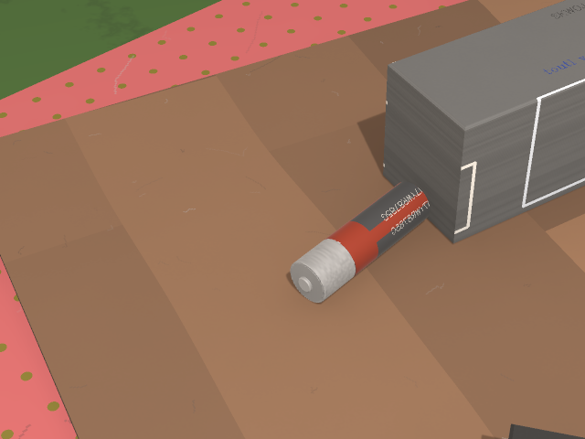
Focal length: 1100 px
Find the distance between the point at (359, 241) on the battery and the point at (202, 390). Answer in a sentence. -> Measured in 3D, the distance from the point at (359, 241) on the battery to the point at (202, 390) is 6.5 centimeters.
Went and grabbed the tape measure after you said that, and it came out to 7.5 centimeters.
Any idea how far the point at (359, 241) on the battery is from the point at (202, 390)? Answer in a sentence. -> The 3D distance between the point at (359, 241) on the battery and the point at (202, 390) comes to 7.5 centimeters.
